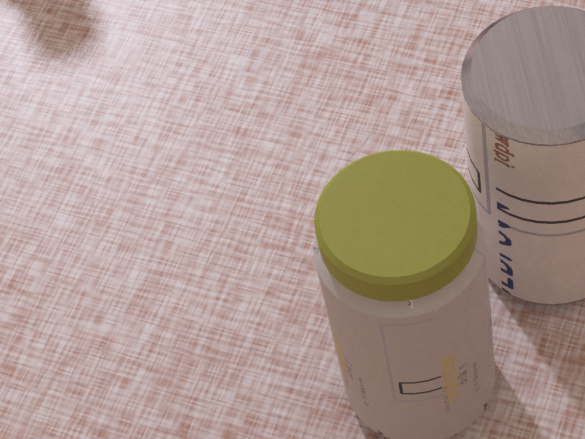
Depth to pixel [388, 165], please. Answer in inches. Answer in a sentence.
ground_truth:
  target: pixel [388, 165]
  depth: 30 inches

Pixel [388, 165] sits 30 inches from the camera.

